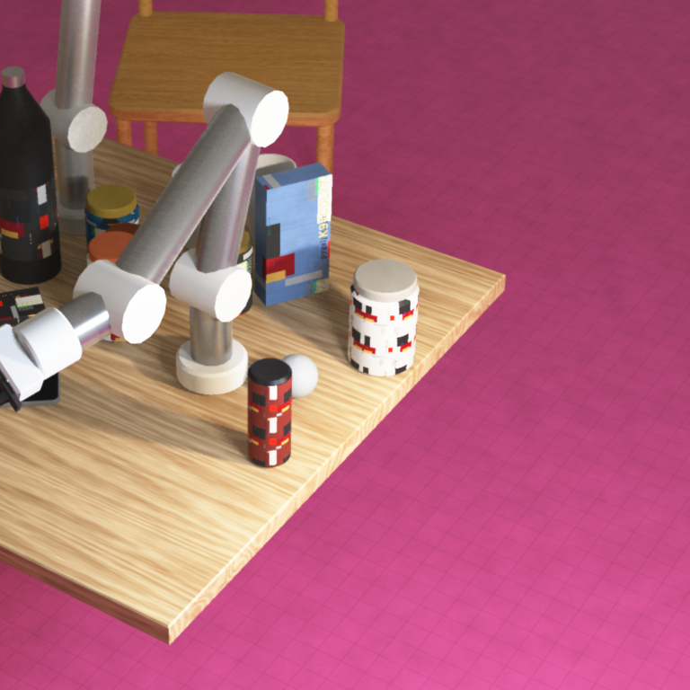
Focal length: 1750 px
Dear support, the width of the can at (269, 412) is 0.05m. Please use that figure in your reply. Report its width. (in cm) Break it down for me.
Physical size ≈ 5.0 cm (given)
So the width is 5.0 cm.
